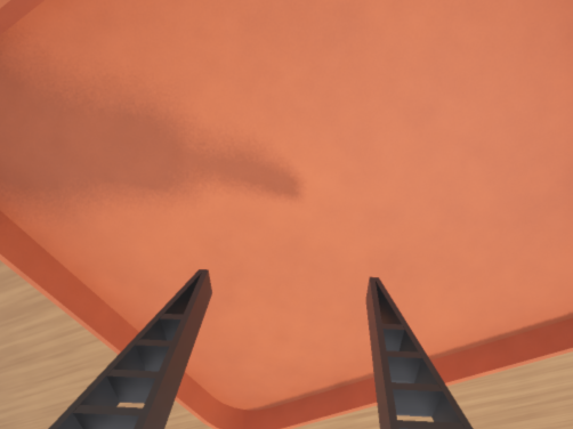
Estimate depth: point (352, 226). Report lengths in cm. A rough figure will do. 20 centimeters, roughly.
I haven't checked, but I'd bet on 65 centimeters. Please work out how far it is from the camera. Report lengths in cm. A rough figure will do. Looks like 20 centimeters.
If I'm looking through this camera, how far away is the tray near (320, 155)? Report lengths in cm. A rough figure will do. It's 18 centimeters away.
